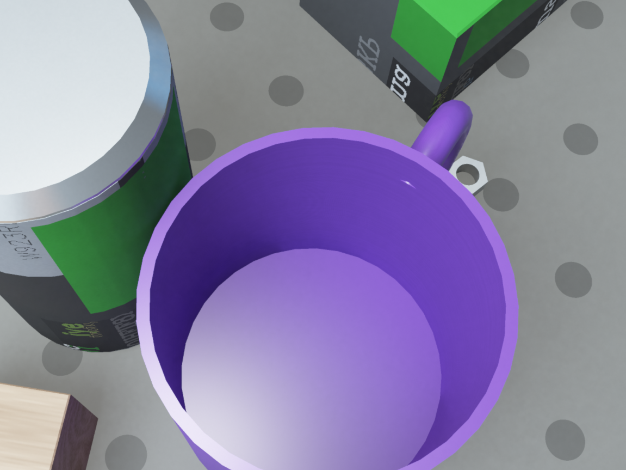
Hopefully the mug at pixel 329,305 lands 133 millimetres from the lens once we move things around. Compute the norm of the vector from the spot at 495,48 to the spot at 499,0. 41 millimetres
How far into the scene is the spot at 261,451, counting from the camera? 272 millimetres
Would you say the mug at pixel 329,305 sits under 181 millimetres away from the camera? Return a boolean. False
